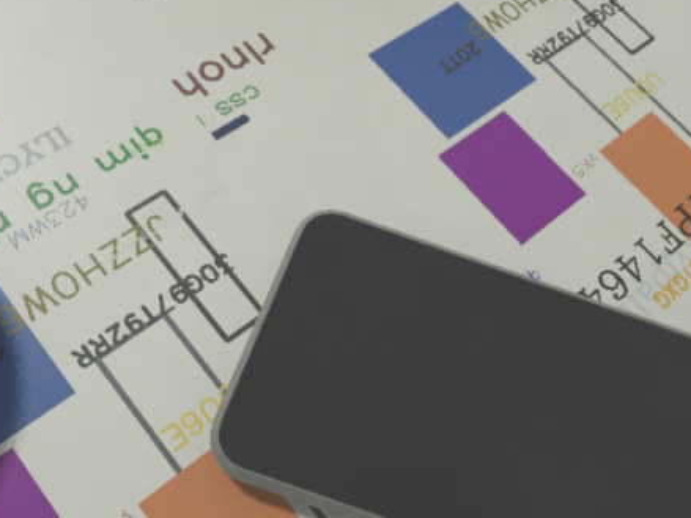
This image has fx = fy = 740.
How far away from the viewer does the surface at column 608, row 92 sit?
It's 8.8 inches away.
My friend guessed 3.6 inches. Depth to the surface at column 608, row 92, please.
It's 8.8 inches away.
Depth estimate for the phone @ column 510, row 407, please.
Looks like 6.8 inches.
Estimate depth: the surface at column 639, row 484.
Somewhere near 6.6 inches.
